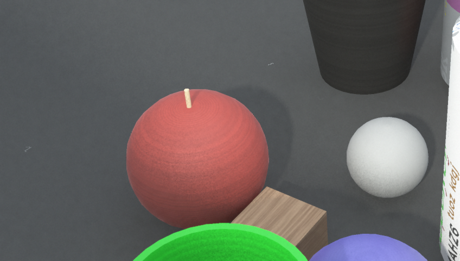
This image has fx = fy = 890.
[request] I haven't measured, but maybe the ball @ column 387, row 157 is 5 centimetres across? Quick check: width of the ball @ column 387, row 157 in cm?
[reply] 4
